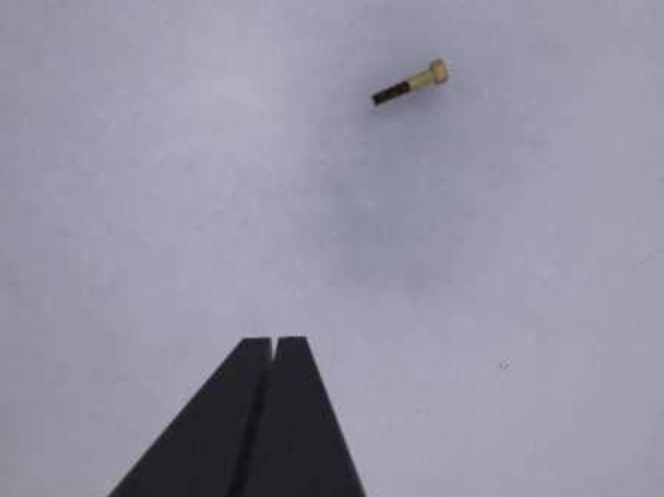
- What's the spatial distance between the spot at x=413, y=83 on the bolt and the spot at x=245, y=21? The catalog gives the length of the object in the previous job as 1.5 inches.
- 2.1 inches
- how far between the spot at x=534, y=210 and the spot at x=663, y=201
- 1.7 inches
